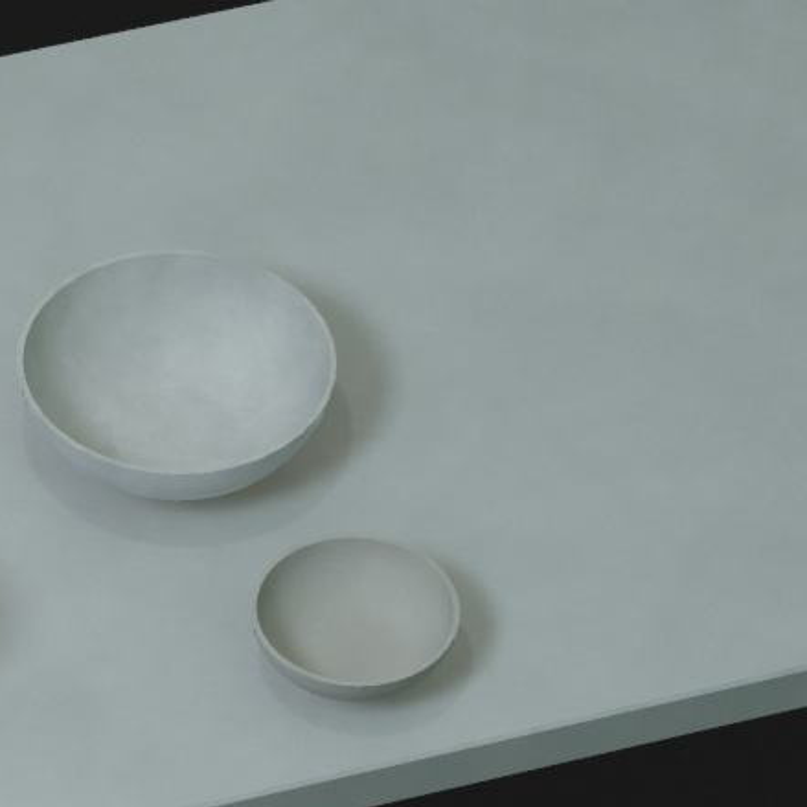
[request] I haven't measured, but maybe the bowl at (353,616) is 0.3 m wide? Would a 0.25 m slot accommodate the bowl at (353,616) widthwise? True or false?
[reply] true
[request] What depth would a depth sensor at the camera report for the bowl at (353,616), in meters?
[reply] 3.28
